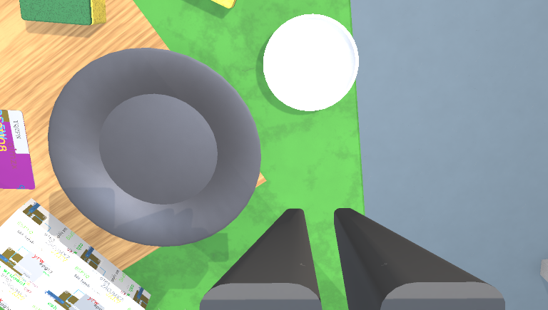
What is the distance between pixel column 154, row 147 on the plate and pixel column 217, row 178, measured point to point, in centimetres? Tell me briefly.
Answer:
Somewhere around 7.2cm.
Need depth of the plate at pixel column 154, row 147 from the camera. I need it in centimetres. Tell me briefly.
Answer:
The camera is 42.8cm from the plate at pixel column 154, row 147.
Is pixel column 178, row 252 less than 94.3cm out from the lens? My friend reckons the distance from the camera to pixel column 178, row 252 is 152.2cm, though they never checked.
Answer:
Yes
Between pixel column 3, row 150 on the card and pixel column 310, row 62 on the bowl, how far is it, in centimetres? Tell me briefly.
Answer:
Around 32.5cm.
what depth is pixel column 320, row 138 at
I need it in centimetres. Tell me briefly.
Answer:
I'd estimate 43.1cm.
